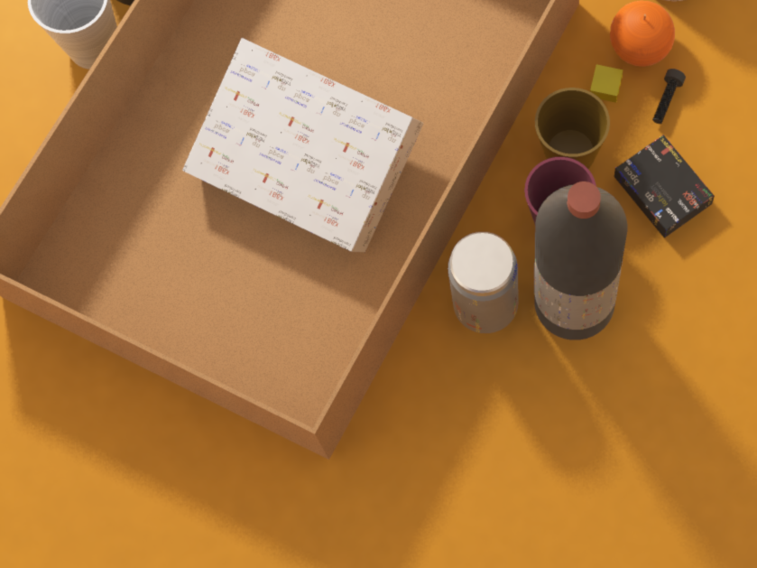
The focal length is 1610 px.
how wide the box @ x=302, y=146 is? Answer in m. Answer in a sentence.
Measured across, the box @ x=302, y=146 comes to 0.21 meters.
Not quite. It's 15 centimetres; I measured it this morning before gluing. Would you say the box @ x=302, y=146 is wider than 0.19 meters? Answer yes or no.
no
